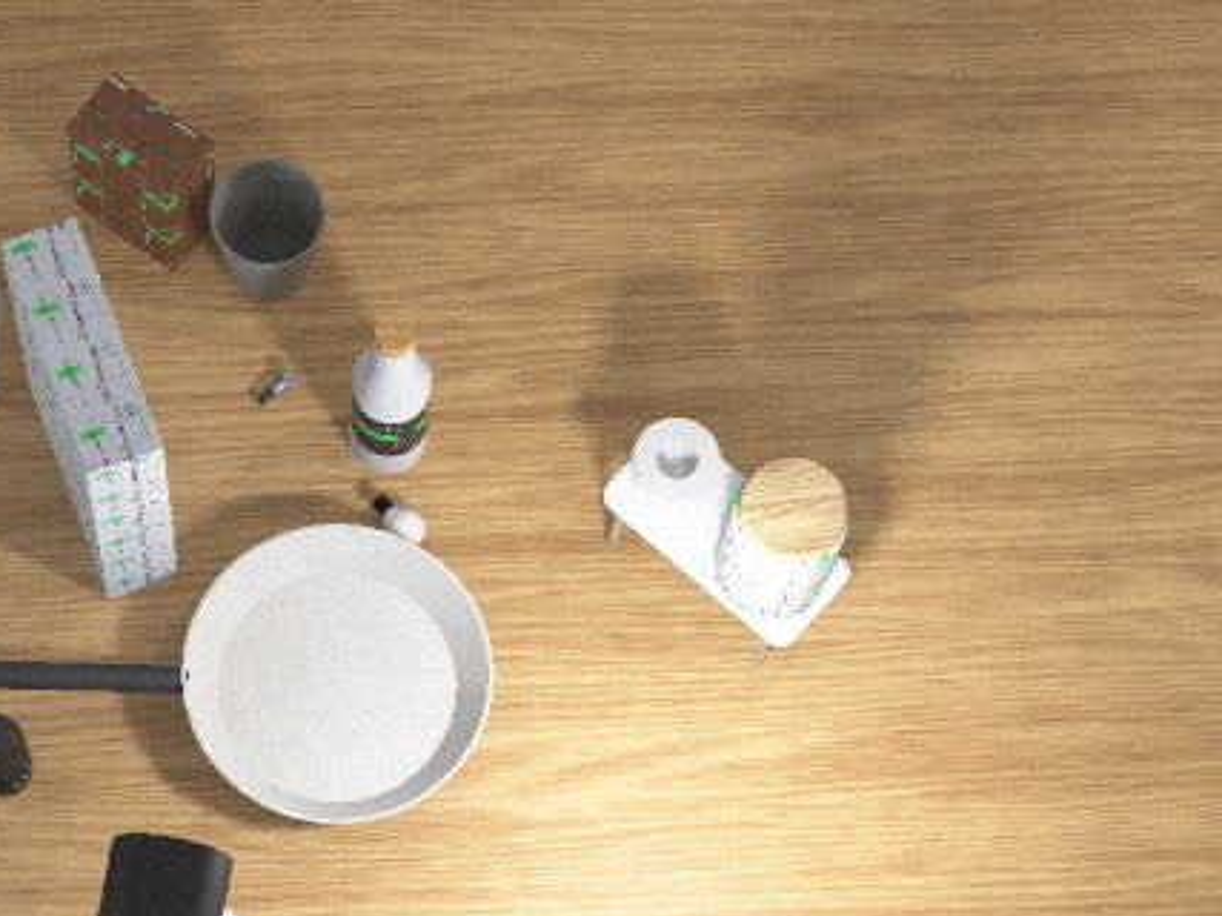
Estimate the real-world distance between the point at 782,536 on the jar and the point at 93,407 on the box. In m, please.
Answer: About 0.5 metres.
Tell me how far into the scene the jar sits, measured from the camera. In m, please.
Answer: About 2.61 metres.
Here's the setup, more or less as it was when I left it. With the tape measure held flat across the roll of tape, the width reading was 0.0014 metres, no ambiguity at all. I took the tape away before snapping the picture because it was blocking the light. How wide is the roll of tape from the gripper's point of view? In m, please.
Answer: Roughly 0.07 metres. The 0.0014 metres figure must have the wrong number or unit.
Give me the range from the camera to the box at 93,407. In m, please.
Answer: About 2.58 metres.
